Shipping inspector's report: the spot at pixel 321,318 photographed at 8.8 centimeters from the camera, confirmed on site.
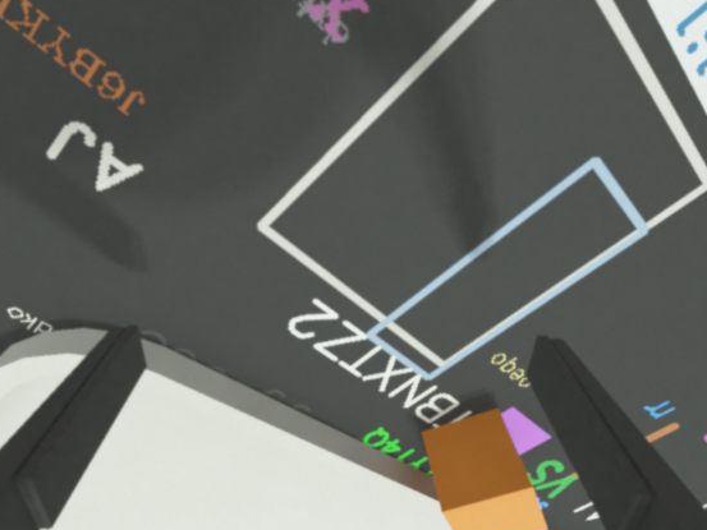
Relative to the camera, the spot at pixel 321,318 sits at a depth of 8.8 centimeters.
